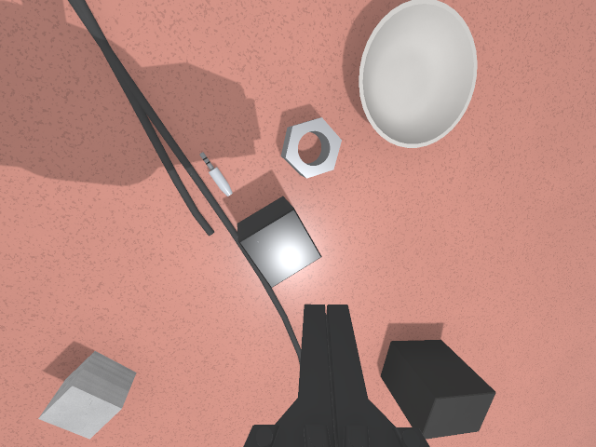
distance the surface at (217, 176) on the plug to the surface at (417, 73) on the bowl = 0.178 m
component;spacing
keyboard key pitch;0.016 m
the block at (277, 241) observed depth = 0.186 m
